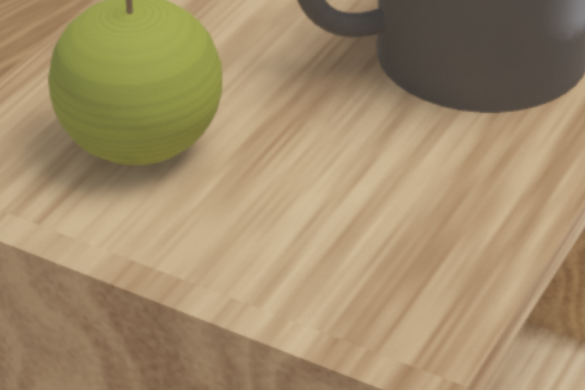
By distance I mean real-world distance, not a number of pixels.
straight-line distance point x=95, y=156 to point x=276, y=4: 0.13m.
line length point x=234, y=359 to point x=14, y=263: 0.09m.
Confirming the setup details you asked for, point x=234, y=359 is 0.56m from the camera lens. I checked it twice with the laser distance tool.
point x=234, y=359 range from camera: 0.56m.
